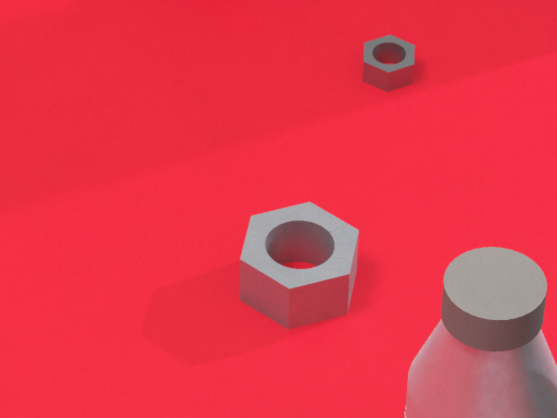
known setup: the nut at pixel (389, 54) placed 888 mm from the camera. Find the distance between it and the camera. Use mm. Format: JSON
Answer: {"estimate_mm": 888}
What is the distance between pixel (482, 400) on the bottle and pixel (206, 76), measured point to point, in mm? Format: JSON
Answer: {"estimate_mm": 230}
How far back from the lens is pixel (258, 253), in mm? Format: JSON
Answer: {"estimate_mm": 809}
